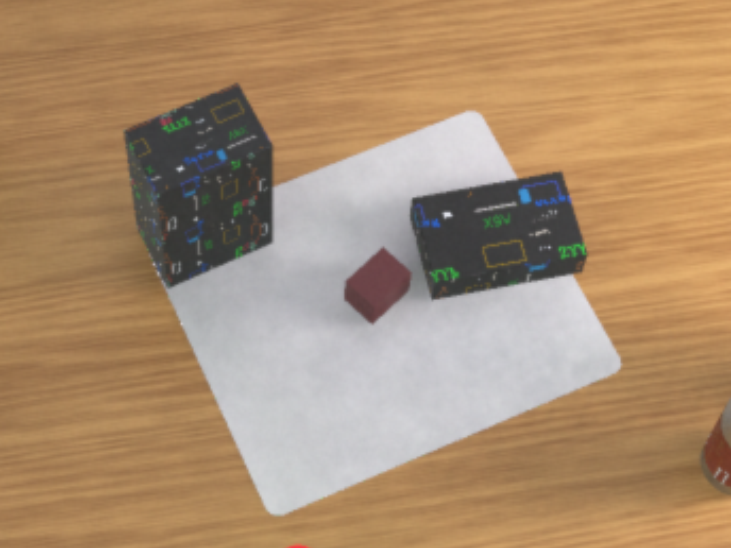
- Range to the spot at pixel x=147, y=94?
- 1.51 m
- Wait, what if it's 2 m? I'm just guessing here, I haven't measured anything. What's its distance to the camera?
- 1.51 m
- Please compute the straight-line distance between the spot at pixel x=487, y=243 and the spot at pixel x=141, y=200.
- 0.26 m
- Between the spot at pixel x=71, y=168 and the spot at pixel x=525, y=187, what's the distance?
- 0.35 m
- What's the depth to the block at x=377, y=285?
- 1.42 m
